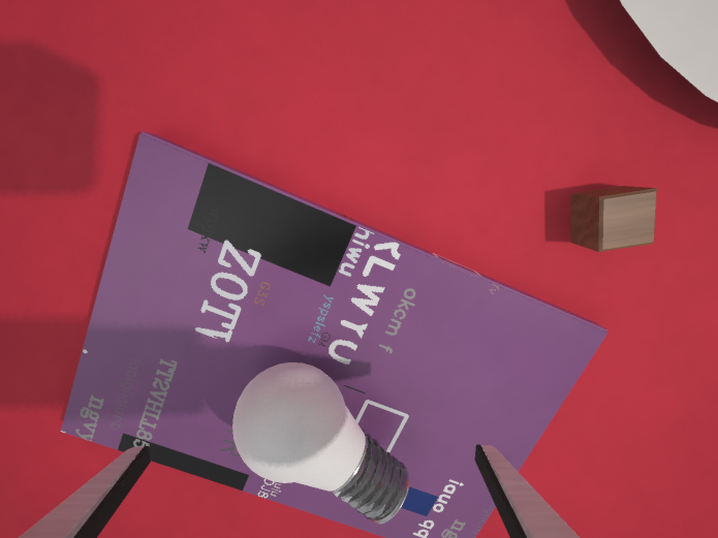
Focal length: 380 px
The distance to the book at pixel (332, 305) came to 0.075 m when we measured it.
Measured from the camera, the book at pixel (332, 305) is 0.075 m away.
